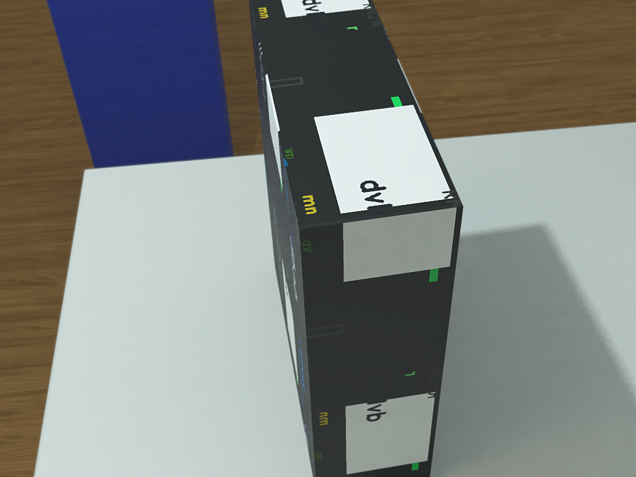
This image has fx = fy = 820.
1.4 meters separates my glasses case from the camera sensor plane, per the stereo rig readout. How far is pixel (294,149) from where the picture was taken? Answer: 0.314 meters.
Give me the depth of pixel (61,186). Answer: 1.973 meters.
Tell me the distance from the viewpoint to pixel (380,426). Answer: 0.378 meters.
